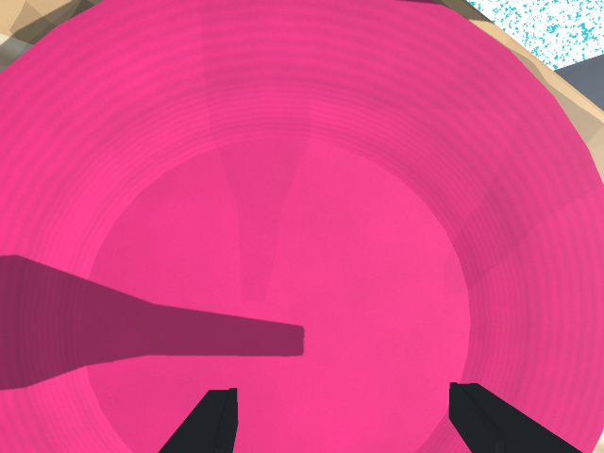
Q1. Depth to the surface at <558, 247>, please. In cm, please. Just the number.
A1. 16

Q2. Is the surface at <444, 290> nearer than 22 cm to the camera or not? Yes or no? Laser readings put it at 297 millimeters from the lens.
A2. no

